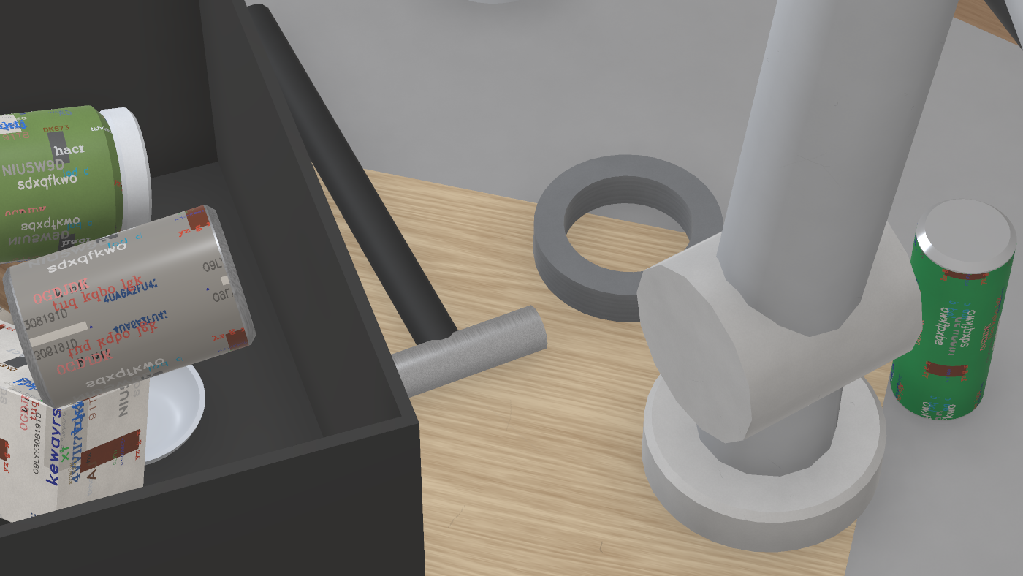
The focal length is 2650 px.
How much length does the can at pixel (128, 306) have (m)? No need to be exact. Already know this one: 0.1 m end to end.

0.1 m

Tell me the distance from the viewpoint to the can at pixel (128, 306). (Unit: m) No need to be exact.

around 1.2 m

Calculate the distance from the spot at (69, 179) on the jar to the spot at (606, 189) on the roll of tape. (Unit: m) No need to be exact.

around 0.3 m

